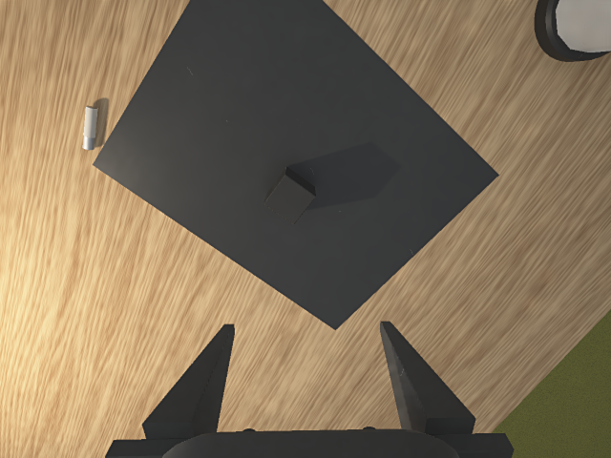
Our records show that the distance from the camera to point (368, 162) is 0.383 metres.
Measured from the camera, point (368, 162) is 0.383 metres away.
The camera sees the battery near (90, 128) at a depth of 0.357 metres.
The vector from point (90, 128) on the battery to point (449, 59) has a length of 0.371 metres.
